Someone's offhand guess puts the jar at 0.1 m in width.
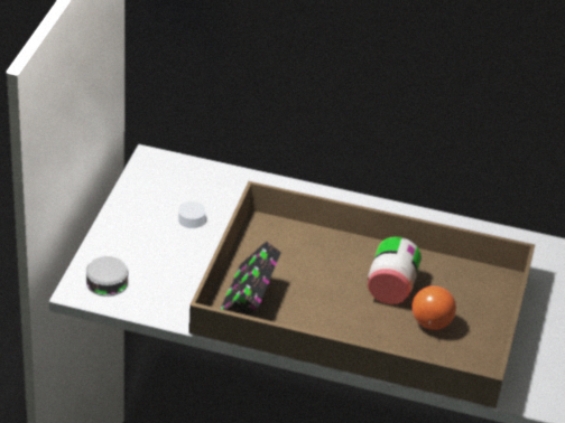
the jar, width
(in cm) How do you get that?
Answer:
Distance from the camera ≈ 311.8 cm
Edges: (372, 263), (414, 277)
Apparent span = √((414 − 372)² + (277 − 263)²) = 44 px
Focal length ≈ 1590 px
True span = distance from the camera × apparent span ÷ focal length = 311.8 × 44 ÷ 1590 = 8.6 cm
